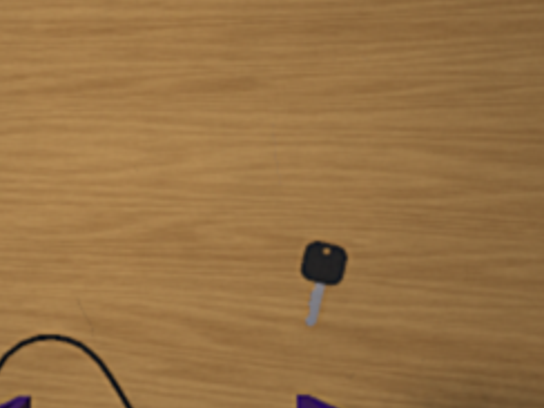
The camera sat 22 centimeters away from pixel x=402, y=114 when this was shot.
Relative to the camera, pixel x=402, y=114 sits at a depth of 22 centimeters.
